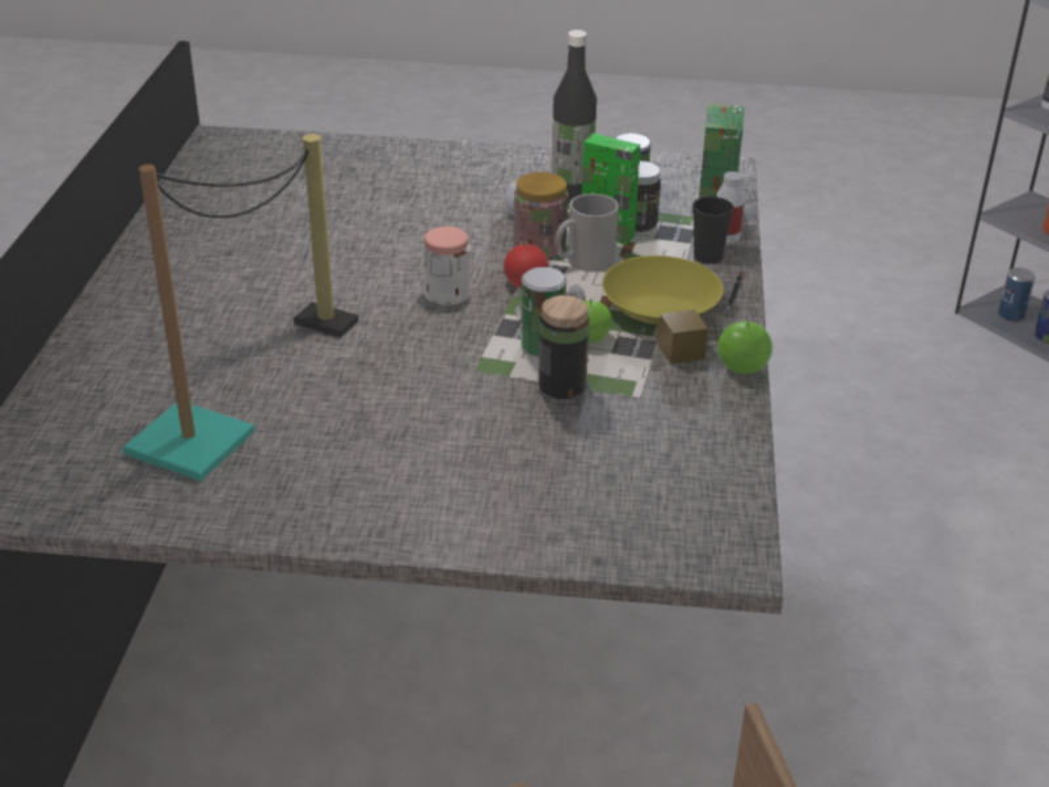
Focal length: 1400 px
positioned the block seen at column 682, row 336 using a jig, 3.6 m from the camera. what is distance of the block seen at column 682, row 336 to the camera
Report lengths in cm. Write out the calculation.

Distance from the camera = 360.0 cm (given)
Answer: 360.0 cm
